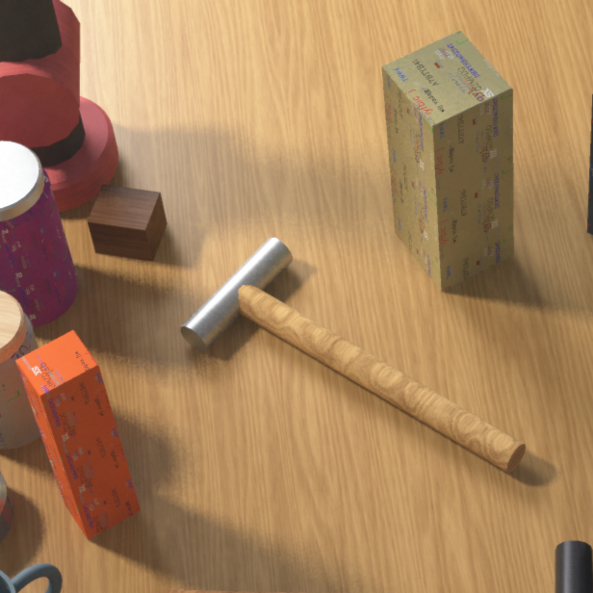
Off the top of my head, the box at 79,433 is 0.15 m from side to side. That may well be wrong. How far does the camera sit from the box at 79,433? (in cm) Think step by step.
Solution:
Real size ≈ 5.2 cm
Endpoints: (46, 446), (115, 423)
Apparent size = √((115 − 46)² + (446 − 423)²) = 73 px
Focal length ≈ 2030 px
Depth = focal length × real size / apparent size = 2030 × 5.2 / 73 = 144.6 cm
